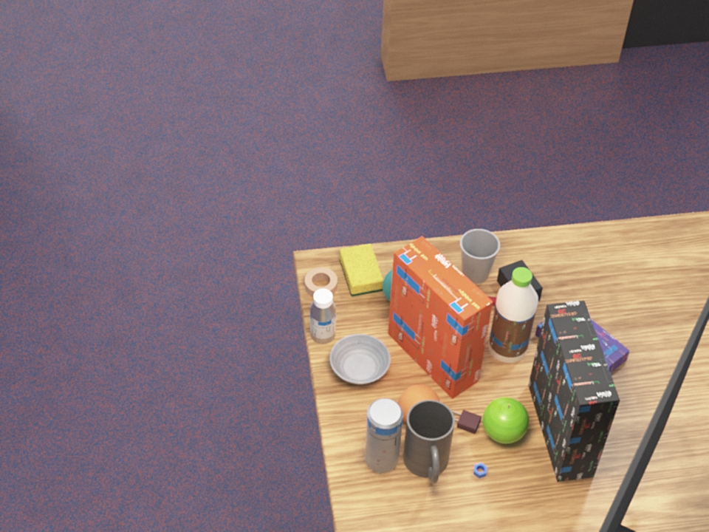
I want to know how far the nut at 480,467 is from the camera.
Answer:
about 6 feet
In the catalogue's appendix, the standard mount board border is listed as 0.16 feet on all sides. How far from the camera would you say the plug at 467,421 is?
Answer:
about 6 feet
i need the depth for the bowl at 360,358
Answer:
about 7 feet
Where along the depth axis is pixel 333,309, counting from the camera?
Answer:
about 6 feet
